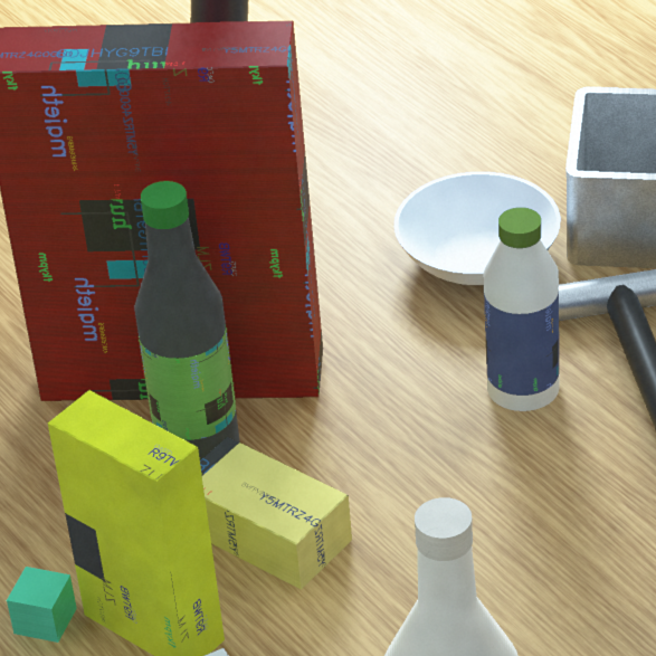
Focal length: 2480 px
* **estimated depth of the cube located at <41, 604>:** 1.63 m
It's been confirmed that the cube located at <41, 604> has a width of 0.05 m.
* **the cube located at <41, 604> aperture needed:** 0.05 m
